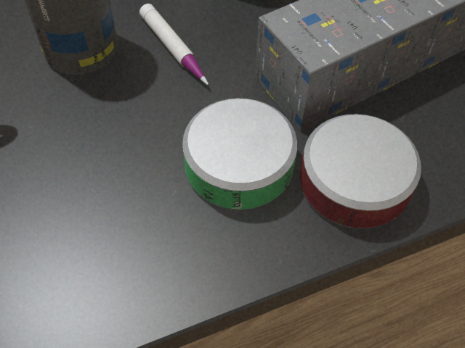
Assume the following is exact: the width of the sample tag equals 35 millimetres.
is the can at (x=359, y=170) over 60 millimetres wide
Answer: Yep.
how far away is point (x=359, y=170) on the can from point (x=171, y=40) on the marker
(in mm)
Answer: They're about 209 millimetres apart.
